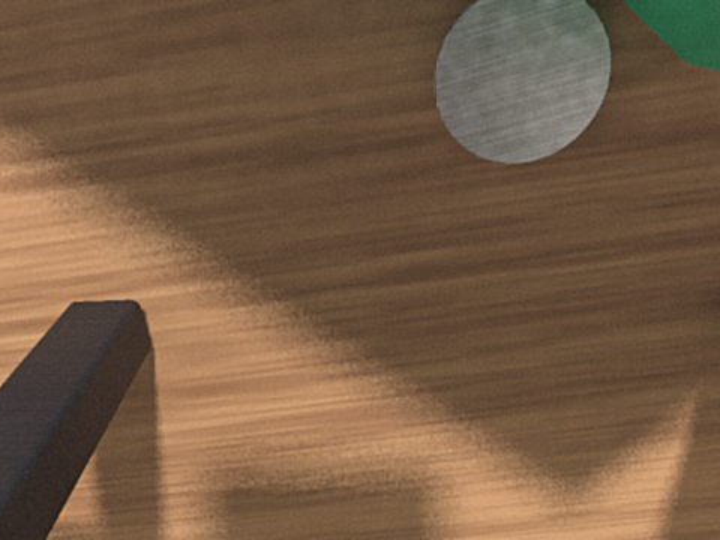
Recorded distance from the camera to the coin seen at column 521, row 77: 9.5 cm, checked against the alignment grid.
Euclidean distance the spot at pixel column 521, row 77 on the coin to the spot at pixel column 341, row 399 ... 7.4 cm
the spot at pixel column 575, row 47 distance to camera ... 9.3 cm
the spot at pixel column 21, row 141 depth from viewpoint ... 10.3 cm
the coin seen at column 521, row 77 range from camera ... 9.5 cm
